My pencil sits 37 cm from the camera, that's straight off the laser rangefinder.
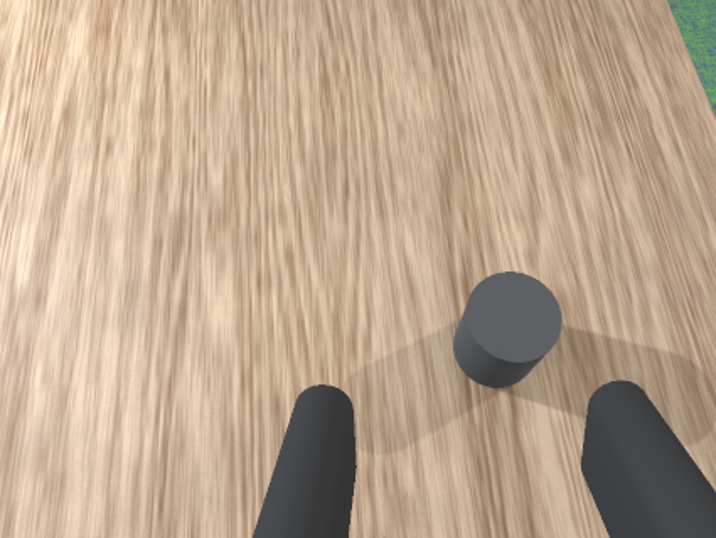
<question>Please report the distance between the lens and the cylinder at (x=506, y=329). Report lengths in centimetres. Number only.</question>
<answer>19.6</answer>
